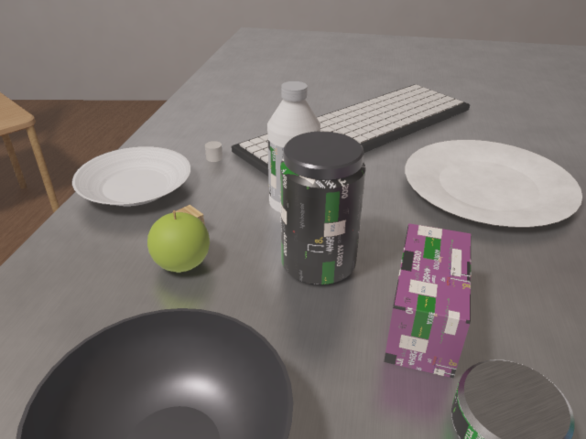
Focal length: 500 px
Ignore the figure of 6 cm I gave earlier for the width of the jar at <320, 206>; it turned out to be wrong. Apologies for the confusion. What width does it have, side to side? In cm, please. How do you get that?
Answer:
Depth ~ 50.2 cm
Opposite edges: (281, 207), (361, 207)
Size in the image = 361 - 281 = 80 px
True size = depth * size in the image / focal length = 50.2 * 80 / 500 = 8.0 cm
